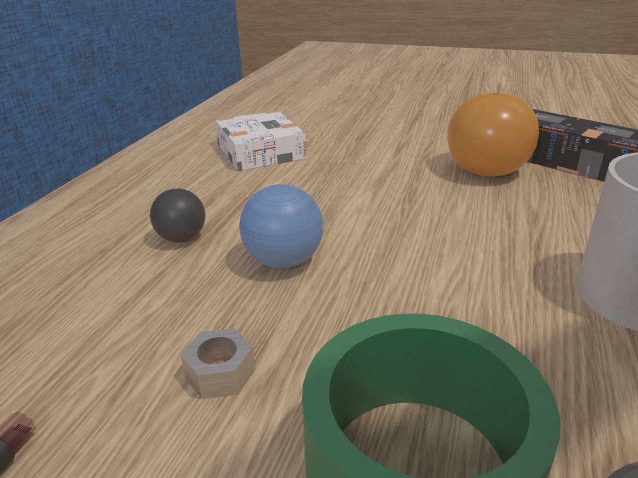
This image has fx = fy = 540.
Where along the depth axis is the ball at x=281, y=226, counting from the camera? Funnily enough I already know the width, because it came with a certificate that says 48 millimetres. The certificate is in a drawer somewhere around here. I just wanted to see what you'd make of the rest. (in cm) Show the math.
Real size ≈ 4.8 cm, as given
Endpoints: (239, 226), (322, 226)
Size in pixels = 322 - 239 = 83 px
Depth = focal length × real size / size in pixels = 540 × 4.8 / 83 = 31.2 cm
